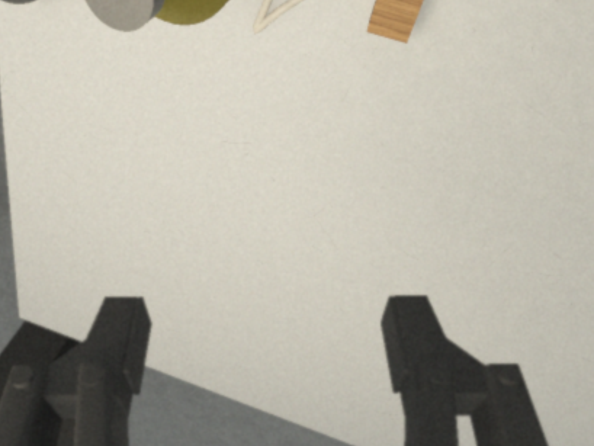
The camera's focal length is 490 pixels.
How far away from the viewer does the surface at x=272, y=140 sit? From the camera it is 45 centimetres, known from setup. 45 centimetres, going by the figure you gave.
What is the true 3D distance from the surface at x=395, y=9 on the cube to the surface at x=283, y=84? It comes to 11.1 centimetres.
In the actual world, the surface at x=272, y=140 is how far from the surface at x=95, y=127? I get 17.7 centimetres.
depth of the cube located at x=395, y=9 That's 33.9 centimetres.
